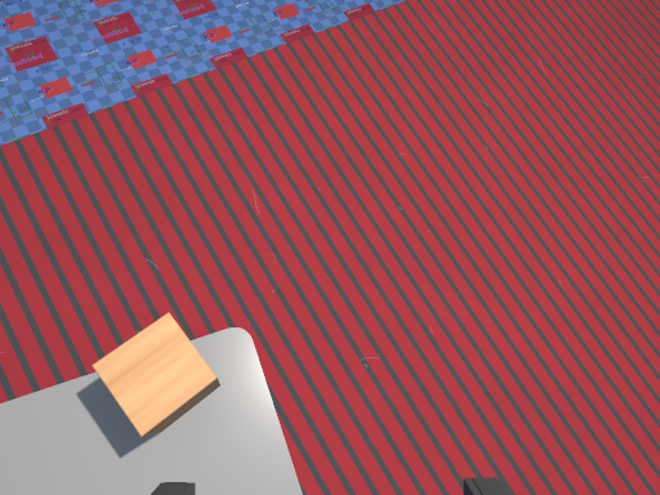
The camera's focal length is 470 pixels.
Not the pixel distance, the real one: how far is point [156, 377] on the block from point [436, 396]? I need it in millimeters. 223 millimeters
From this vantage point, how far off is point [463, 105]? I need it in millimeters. 495 millimeters
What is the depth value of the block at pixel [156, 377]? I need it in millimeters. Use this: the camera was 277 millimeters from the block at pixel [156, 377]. 277 millimeters
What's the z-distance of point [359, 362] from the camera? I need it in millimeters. 384 millimeters
